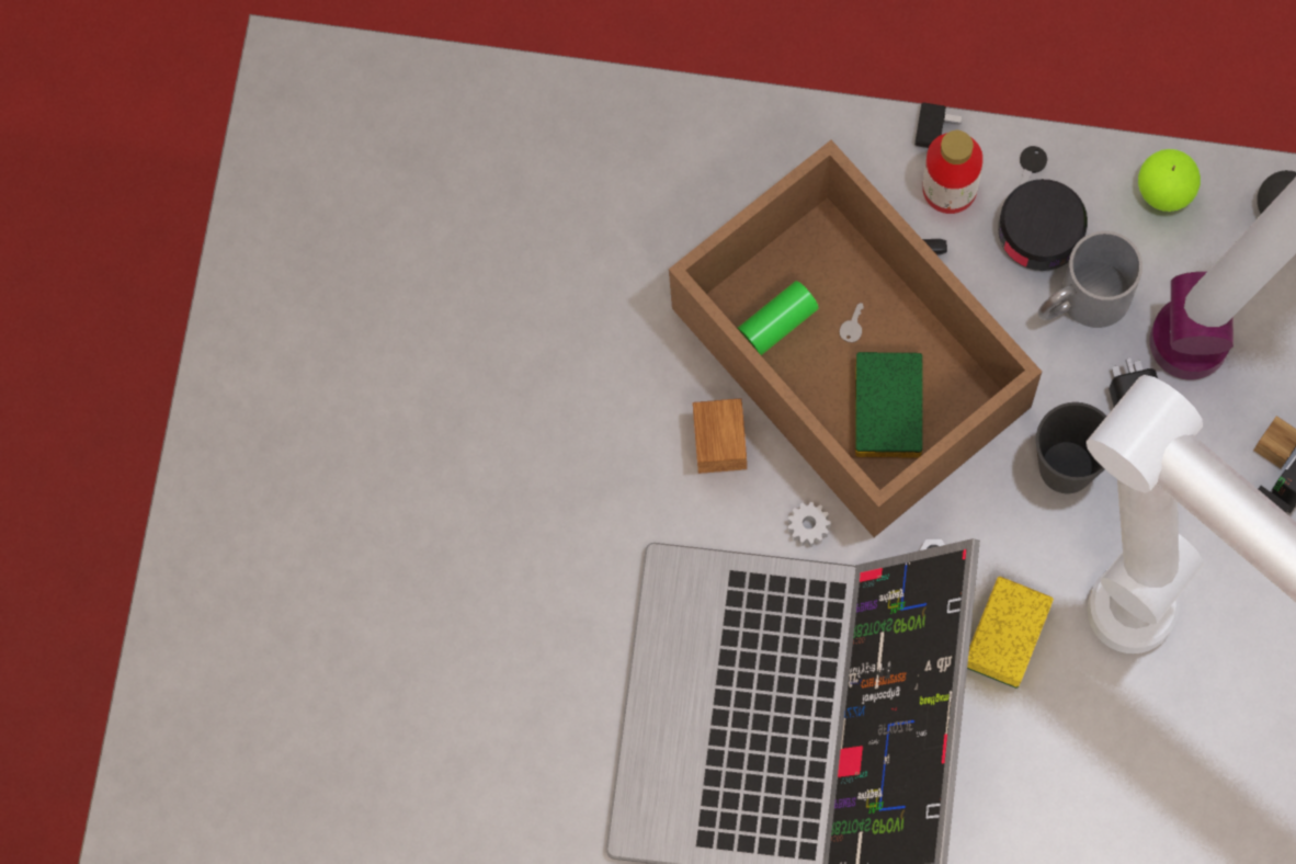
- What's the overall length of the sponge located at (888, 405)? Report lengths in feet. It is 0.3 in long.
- That 0.3 in doesn't fit this picture. I'd estimate 0.3 ft.
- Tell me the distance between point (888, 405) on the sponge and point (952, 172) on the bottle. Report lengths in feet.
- 0.8 ft
